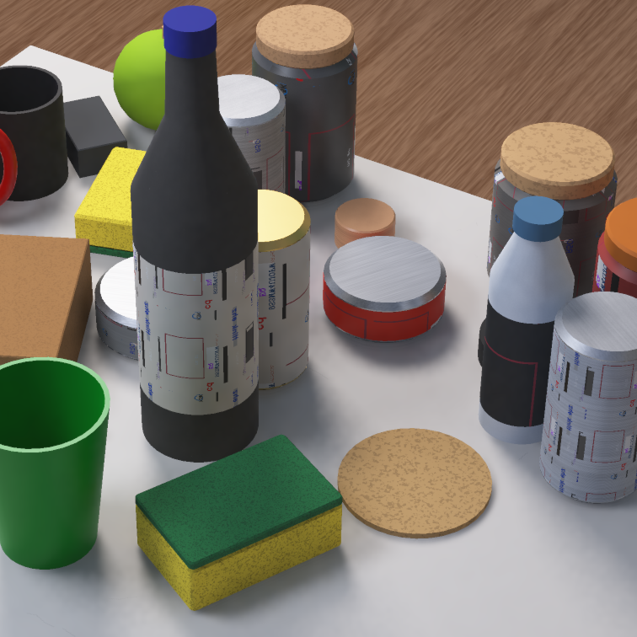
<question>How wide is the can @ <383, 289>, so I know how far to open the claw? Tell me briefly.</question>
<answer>0.08 m, roughly.</answer>
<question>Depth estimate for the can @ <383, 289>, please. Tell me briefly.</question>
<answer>1.37 m.</answer>
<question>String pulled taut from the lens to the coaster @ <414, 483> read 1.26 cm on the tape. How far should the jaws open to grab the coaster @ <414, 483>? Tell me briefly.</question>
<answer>roughly 0.1 m</answer>
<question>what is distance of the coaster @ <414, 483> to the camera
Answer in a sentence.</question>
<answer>That 1.26 cm doesn't fit this picture. I'd estimate 1.26 m.</answer>
